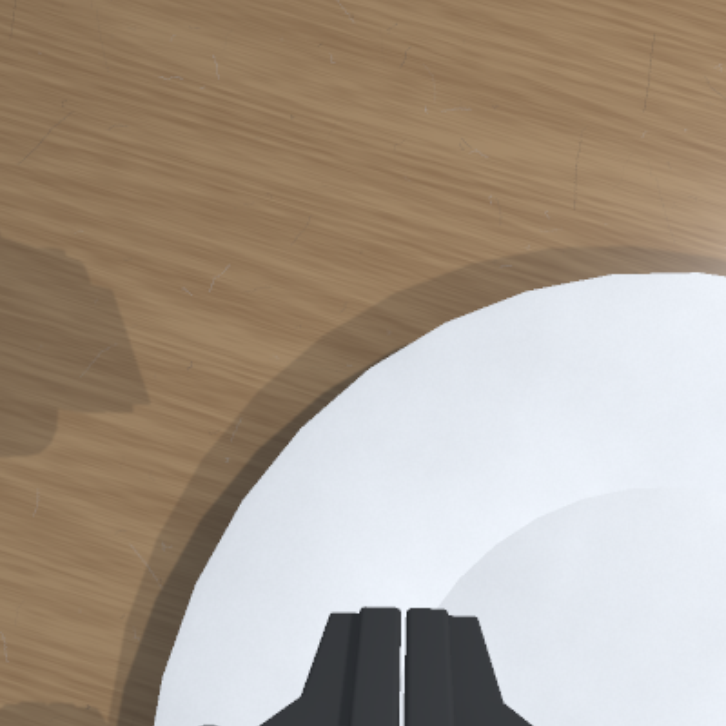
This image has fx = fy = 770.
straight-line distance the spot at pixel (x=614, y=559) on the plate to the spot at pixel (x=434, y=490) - 0.05 m
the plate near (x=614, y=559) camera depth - 0.2 m
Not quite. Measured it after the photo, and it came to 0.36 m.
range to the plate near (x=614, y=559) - 0.36 m
